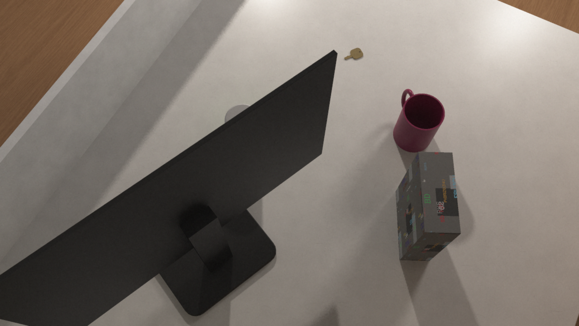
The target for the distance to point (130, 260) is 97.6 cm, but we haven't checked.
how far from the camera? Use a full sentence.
The range from the camera to point (130, 260) is 80.7 cm.

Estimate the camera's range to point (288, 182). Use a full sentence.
Measured from the camera, point (288, 182) is 115.5 cm away.

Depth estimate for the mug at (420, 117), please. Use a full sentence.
Seen from the camera, the mug at (420, 117) lies at a depth of 120 cm.

